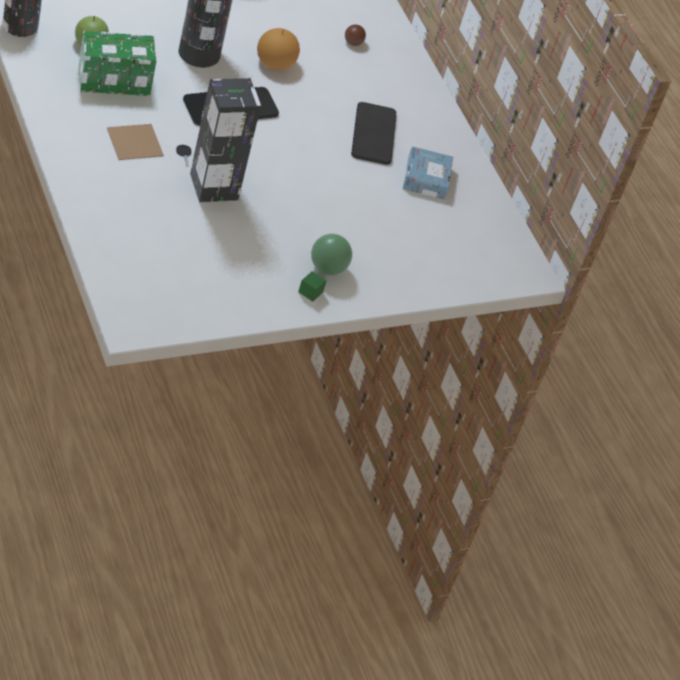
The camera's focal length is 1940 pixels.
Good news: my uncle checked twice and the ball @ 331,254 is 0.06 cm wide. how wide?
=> That 0.06 cm doesn't fit this picture. I'd estimate 0.06m.
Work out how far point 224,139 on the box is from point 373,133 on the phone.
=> 0.38m
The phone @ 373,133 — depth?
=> 3.36m
